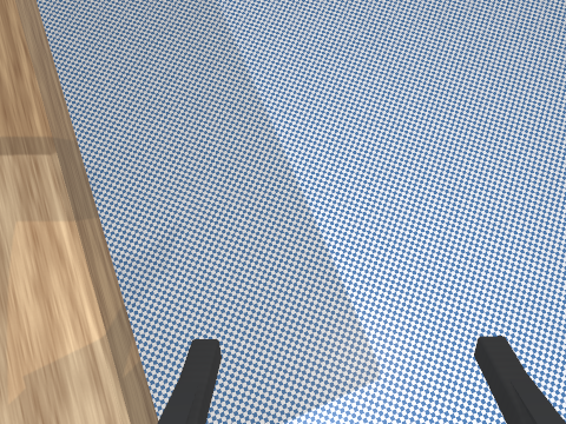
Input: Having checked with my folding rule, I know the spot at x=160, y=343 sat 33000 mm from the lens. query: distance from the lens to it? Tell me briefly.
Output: Roughly 904 mm. The 33000 mm figure must have the wrong number or unit.
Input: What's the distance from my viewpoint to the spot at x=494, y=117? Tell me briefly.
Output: Looks like 1006 mm.
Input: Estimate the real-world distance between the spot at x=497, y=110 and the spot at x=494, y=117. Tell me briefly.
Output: 22 mm
